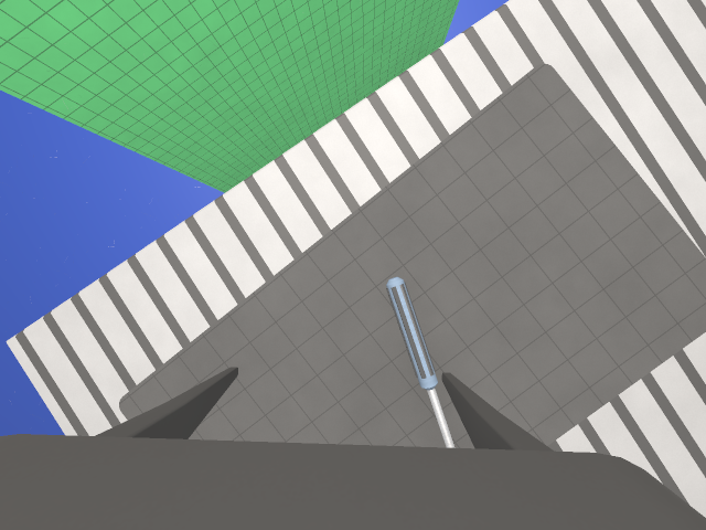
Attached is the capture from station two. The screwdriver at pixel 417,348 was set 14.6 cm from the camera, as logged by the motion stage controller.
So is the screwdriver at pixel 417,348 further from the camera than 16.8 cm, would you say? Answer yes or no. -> no
